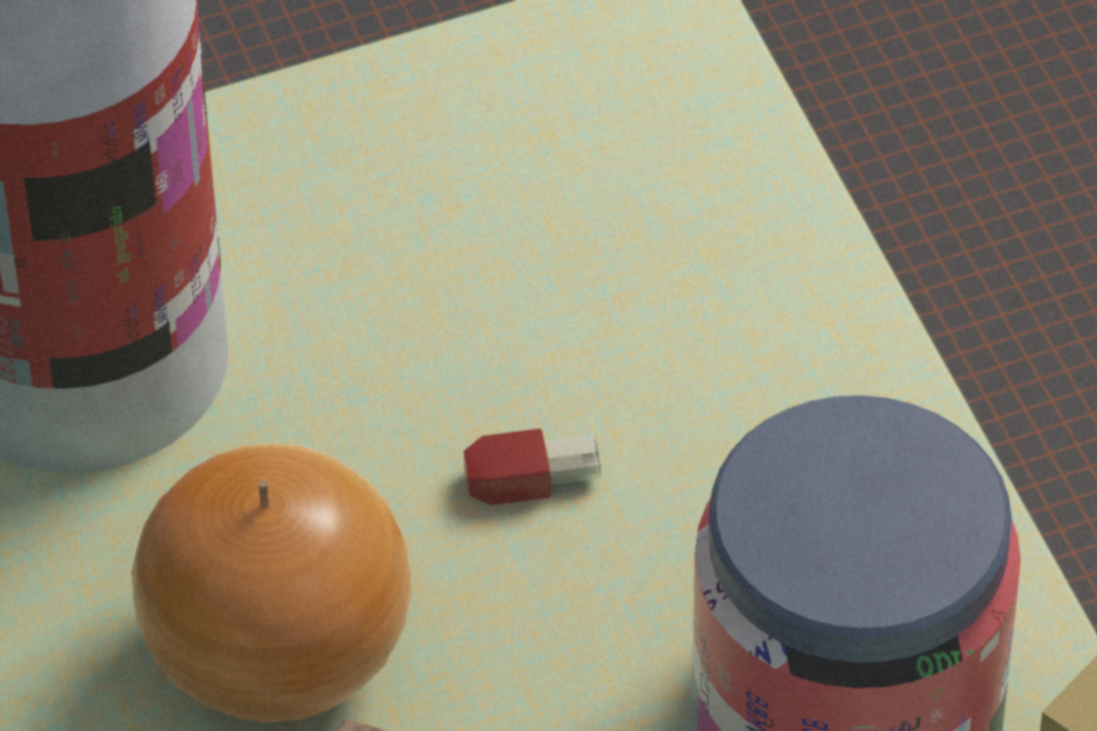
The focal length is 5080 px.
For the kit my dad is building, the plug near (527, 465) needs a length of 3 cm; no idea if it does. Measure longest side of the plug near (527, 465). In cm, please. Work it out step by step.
Depth ≈ 147.2 cm
Edges: (465, 473), (598, 455)
Size in the image = √((598 - 465)² + (473 - 455)²) = 134 px
True size = depth × size in the image / focal length = 147.2 × 134 / 5080 = 3.9 cm
